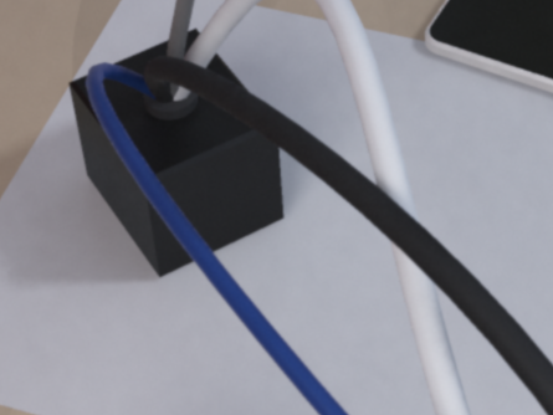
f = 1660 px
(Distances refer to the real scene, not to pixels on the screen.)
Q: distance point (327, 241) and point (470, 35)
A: Between point (327, 241) and point (470, 35), the distance is 14.1 cm.
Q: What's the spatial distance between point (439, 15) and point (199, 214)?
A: The vector from point (439, 15) to point (199, 214) has a length of 18.4 cm.
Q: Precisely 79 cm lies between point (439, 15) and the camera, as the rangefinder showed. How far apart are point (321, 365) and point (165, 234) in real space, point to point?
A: The vector from point (321, 365) to point (165, 234) has a length of 8.4 cm.
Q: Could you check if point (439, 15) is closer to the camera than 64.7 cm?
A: no
